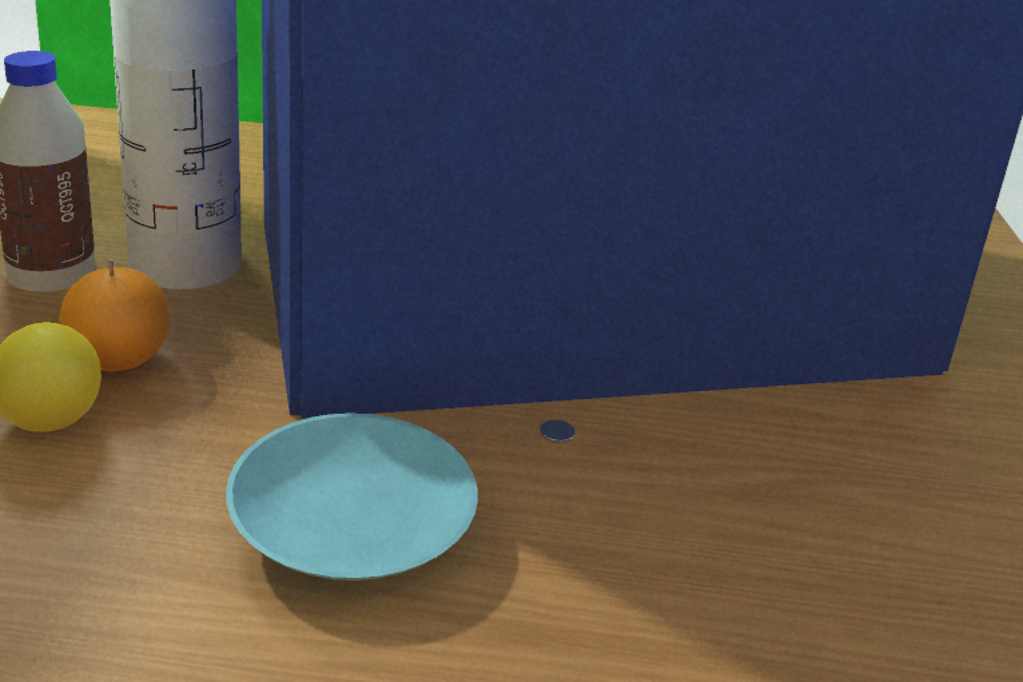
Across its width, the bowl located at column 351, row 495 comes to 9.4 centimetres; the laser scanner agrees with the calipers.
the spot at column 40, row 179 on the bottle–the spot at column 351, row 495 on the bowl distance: 23.2 centimetres.
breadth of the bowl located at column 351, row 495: 9.4 centimetres.
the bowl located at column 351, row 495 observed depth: 44.4 centimetres.
